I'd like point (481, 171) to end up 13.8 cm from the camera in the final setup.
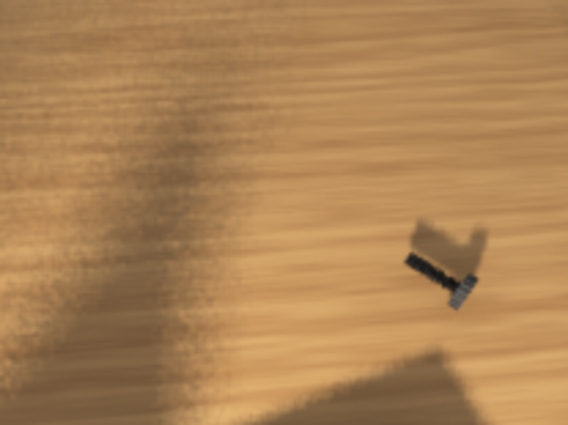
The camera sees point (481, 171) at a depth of 37.3 cm.
